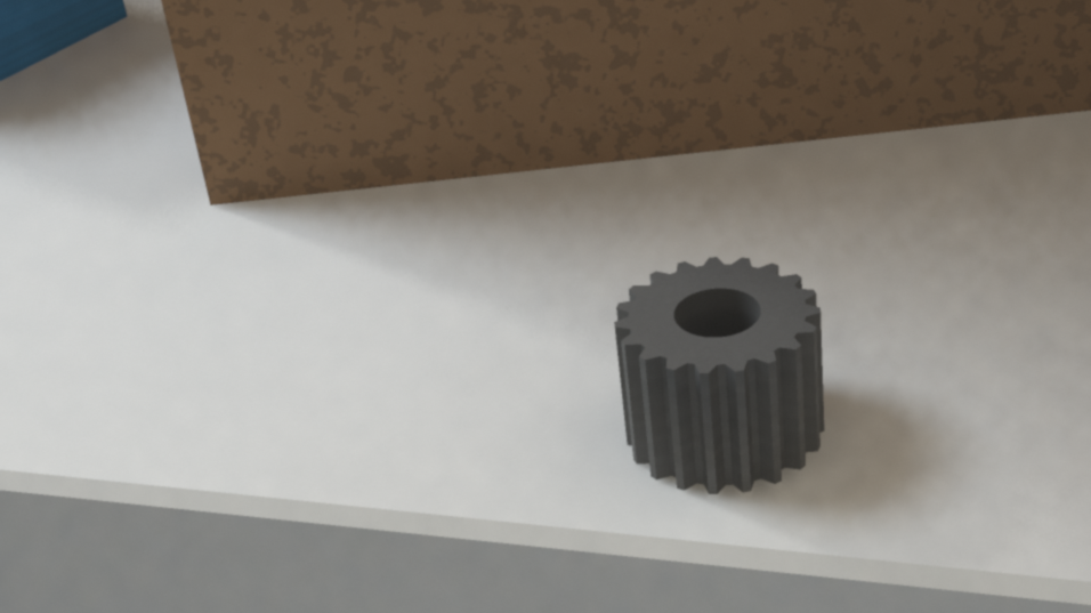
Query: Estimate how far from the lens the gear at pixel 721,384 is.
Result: The depth is 24.3 cm.
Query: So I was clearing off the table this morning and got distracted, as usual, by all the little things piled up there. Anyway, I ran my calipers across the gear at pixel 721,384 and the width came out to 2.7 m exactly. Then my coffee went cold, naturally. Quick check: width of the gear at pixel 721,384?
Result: About 2.7 cm, going by the photo. Is 2.7 m a typo?
